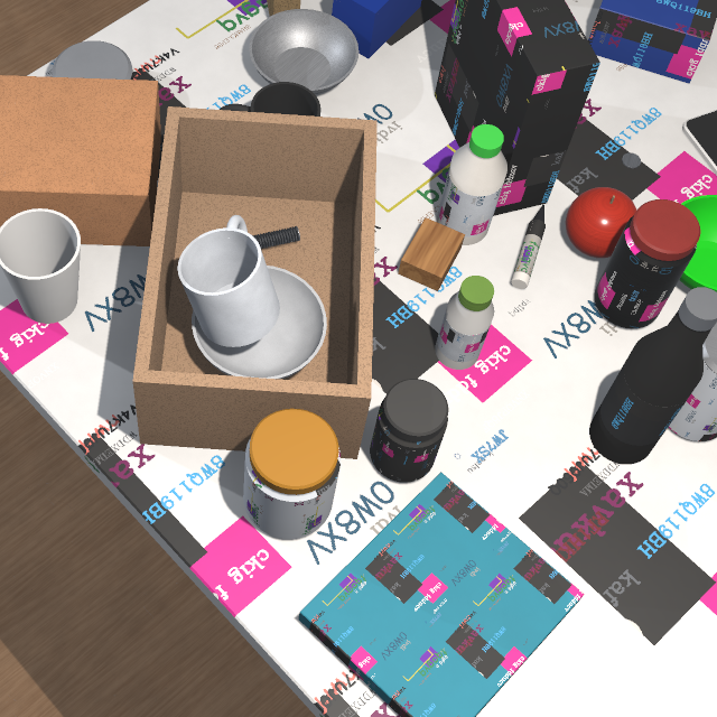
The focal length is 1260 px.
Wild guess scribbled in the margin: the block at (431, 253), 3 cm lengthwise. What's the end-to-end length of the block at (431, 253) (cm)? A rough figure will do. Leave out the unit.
6

